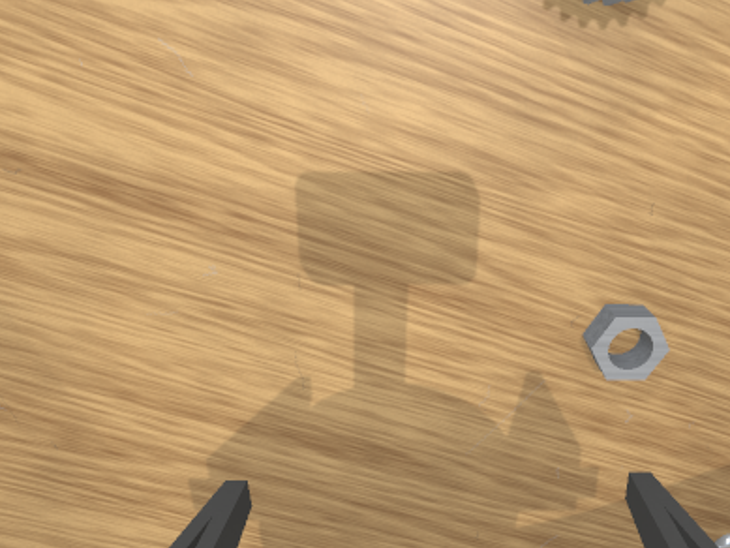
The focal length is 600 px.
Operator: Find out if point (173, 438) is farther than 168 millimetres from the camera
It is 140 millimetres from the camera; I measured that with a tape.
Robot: Nope.
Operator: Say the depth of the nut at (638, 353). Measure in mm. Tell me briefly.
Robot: Depth: 121 millimetres.
